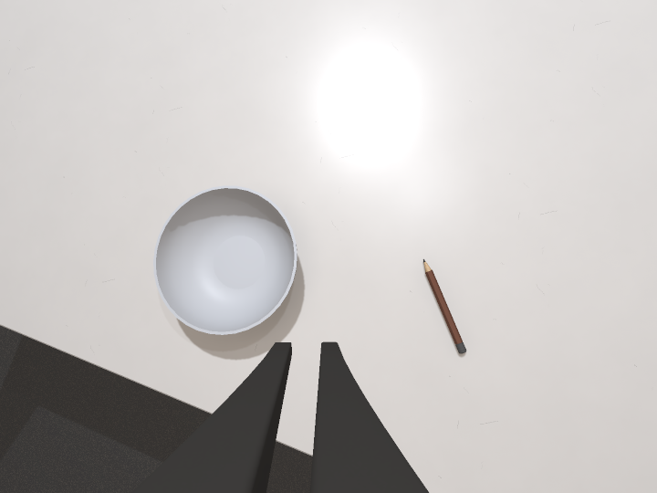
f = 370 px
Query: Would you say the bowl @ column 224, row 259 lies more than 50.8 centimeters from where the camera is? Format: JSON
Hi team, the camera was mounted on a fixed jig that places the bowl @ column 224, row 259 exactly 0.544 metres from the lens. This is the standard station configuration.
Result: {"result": true}
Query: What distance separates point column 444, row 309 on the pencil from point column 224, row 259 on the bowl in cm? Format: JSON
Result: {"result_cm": 31.4}
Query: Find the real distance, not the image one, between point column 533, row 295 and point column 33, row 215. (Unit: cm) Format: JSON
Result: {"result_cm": 75.7}
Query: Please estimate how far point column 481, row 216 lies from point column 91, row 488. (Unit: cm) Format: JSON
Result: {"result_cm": 181.6}
